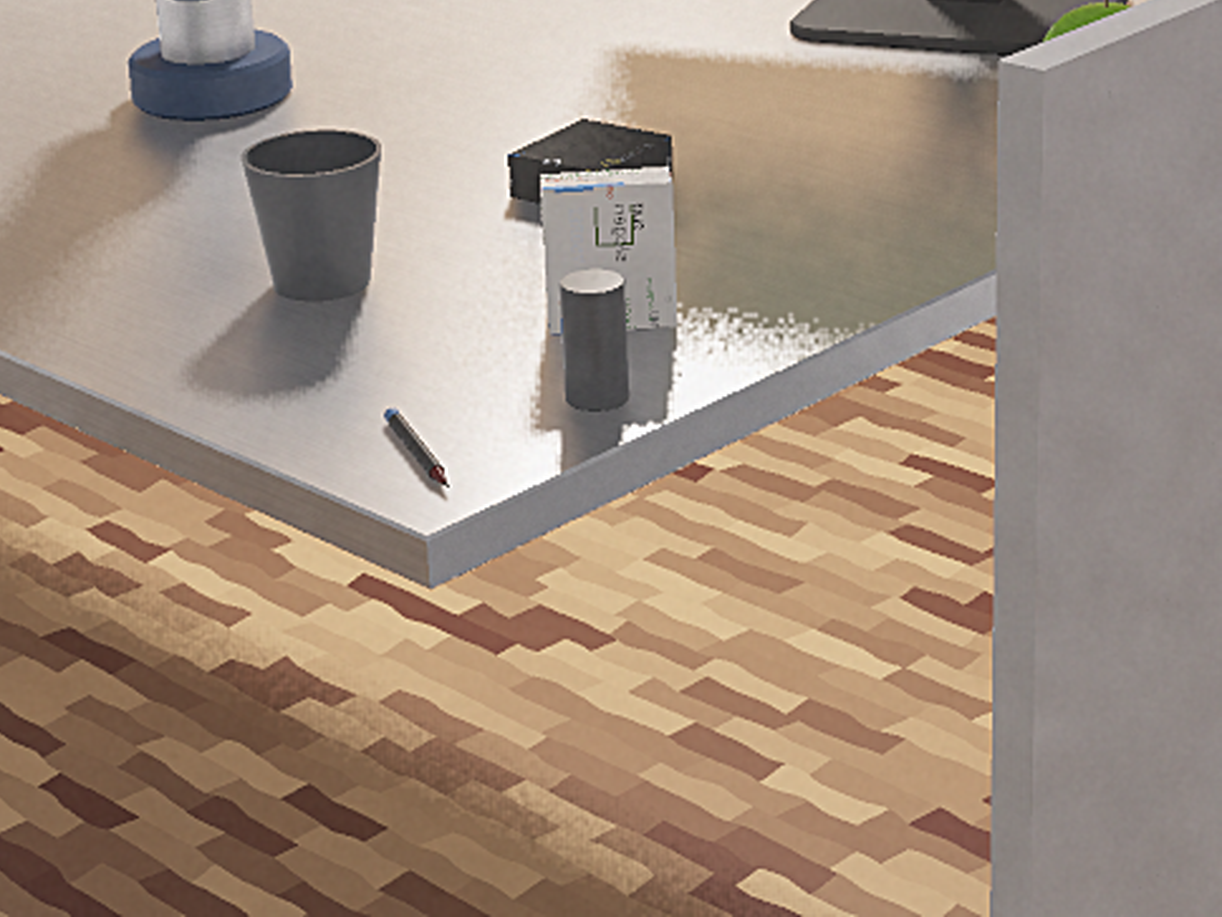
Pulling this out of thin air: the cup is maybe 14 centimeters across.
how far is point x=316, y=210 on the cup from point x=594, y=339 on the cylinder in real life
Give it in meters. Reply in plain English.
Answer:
From point x=594, y=339 on the cylinder to point x=316, y=210 on the cup it is 0.23 m.
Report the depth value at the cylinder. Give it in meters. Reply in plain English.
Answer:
The scene depth at the cylinder is 1.54 m.
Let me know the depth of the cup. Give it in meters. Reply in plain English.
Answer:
The camera is separated from the cup by 1.69 m.
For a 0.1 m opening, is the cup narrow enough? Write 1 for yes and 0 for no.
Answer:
1
